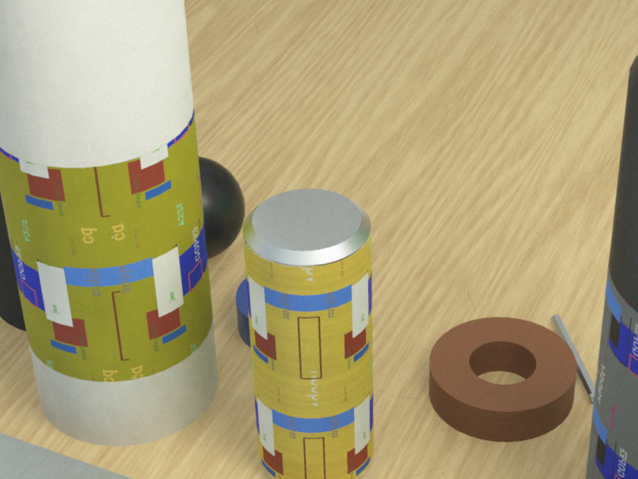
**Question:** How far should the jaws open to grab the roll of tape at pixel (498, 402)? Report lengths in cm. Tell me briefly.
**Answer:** Somewhere near 6.9 centimetres.

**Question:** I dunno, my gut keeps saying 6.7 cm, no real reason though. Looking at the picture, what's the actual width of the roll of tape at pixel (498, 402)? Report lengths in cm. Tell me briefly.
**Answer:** 6.9 centimetres

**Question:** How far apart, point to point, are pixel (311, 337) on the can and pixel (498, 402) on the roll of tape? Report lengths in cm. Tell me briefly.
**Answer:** Close to 11.9 centimetres.

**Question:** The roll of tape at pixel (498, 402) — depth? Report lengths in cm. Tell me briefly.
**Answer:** About 70.2 centimetres from the camera.

